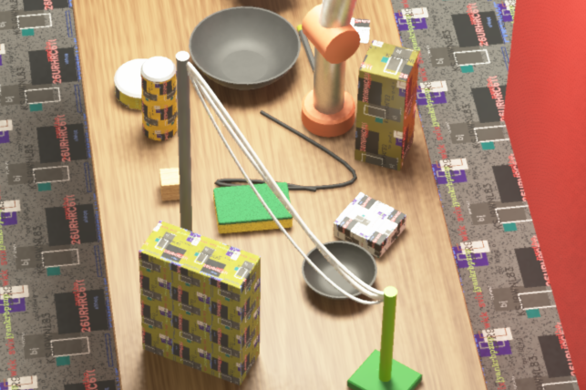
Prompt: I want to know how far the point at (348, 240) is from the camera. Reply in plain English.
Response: Along the camera's viewing axis, the point at (348, 240) is 3.78 meters out.

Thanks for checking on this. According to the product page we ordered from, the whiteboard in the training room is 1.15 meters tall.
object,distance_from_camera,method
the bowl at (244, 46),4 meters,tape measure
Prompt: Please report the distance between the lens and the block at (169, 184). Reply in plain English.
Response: The block at (169, 184) is at a depth of 3.76 meters.

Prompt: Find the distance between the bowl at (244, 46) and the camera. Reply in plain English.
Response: The scene depth at the bowl at (244, 46) is 4 meters.

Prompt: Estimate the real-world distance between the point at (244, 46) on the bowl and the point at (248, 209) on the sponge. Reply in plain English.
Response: The vector from the point at (244, 46) on the bowl to the point at (248, 209) on the sponge has a length of 0.36 meters.

